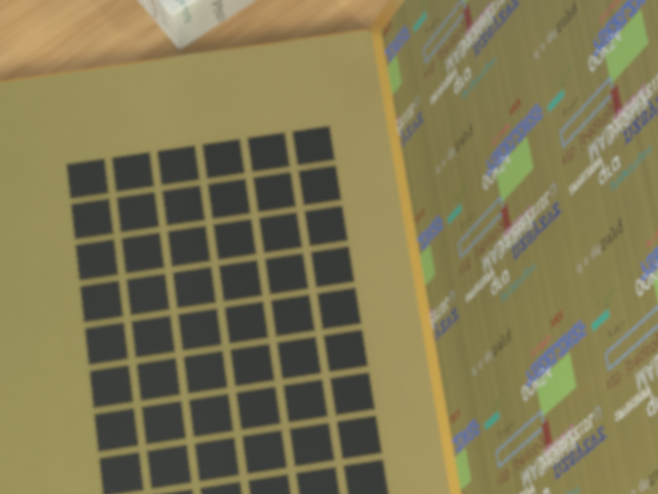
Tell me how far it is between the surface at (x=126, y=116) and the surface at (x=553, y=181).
approx. 225 millimetres
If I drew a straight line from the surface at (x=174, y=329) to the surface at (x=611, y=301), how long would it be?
approx. 218 millimetres
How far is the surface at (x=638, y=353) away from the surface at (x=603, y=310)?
approx. 29 millimetres
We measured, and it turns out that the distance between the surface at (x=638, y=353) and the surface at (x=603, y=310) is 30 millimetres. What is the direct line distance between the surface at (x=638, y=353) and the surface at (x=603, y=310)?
30 millimetres
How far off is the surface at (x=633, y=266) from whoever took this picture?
approx. 847 millimetres
